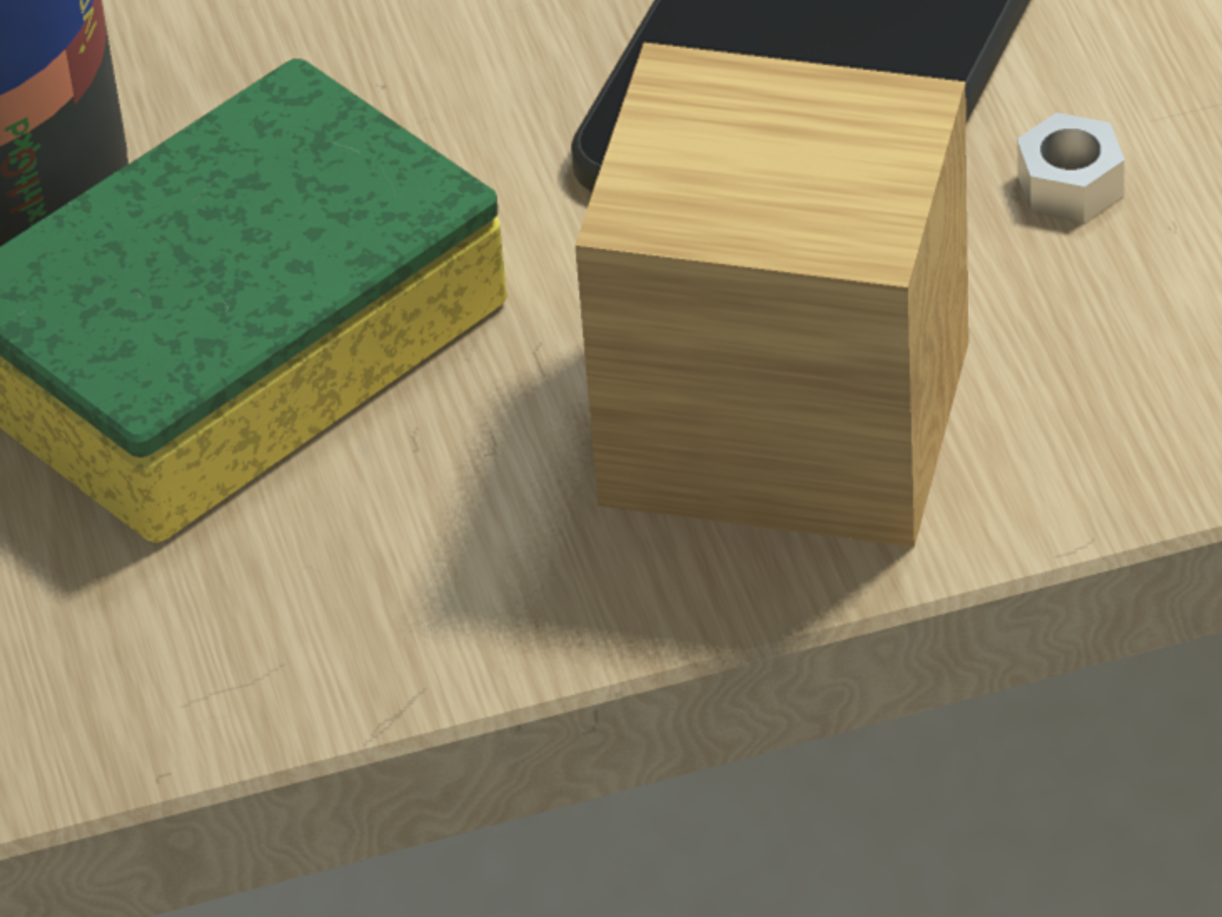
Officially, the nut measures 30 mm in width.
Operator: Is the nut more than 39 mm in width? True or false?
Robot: false
